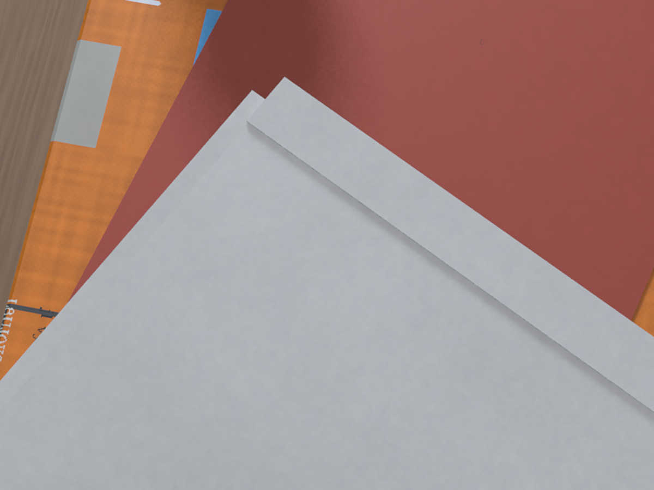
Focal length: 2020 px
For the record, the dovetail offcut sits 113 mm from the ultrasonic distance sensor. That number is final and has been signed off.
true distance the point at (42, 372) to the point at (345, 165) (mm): 72
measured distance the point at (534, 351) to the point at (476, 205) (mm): 549
